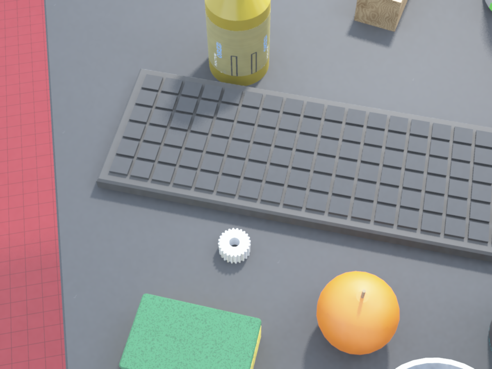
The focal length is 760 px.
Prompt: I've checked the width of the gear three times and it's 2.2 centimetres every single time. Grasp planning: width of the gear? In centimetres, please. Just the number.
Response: 2.2

